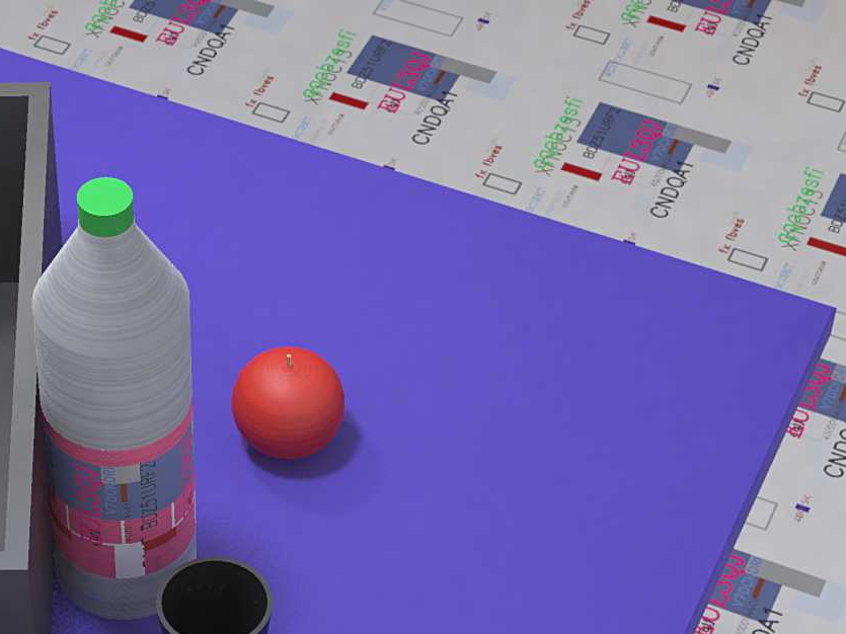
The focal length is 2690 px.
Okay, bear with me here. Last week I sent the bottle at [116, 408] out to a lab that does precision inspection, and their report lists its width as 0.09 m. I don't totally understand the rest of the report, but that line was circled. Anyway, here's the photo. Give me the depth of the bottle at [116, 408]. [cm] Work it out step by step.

True size = 9.0 cm (as stated)
Opposite edges: (41, 400), (192, 396)
Size in the image = sqrt((192 - 41)^2 + (400 - 396)^2) = 151 px
Depth = focal length * true size / size in the image = 2690 * 9.0 / 151 = 160.3 cm
